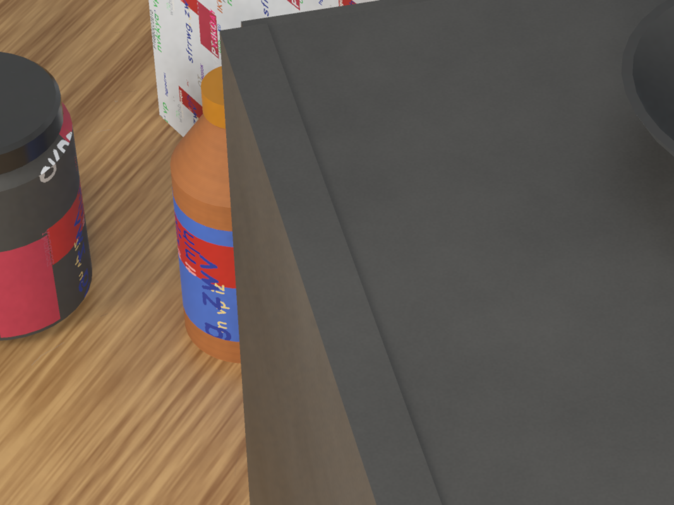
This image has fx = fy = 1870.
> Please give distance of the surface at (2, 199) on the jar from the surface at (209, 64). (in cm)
~15.7 centimeters
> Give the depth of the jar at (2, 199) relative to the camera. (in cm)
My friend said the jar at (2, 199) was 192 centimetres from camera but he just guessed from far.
~84.2 centimeters
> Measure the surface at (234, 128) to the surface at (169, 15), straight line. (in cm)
~41.9 centimeters
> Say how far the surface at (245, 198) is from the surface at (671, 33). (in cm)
~13.4 centimeters
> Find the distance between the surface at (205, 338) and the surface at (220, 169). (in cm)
~10.5 centimeters
